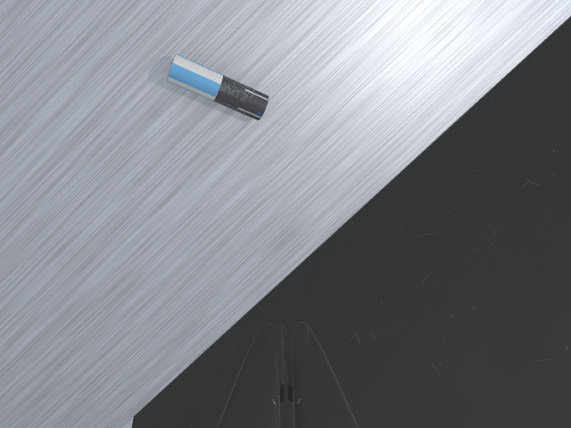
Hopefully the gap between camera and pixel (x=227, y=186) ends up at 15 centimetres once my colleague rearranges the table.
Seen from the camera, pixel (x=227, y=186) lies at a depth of 29 centimetres.
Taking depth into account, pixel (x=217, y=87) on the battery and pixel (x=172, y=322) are 19 centimetres apart.
